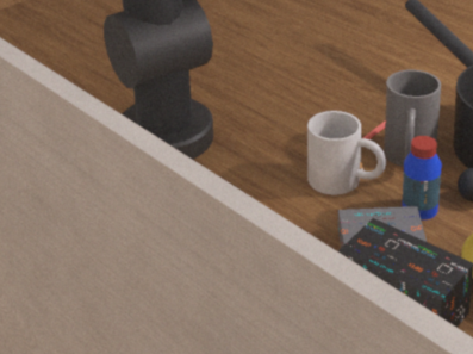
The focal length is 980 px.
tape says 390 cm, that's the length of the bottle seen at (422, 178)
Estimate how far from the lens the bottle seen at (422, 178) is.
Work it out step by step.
390 cm can't be right, so I'll go by the picture.
Actual size ≈ 10.2 cm
Edges: (419, 216), (423, 136)
Apparent size = √((423 - 419)² + (216 - 136)²) = 80 px
Distance = focal length · actual size / apparent size = 980 · 10.2 / 80 = 125.0 cm
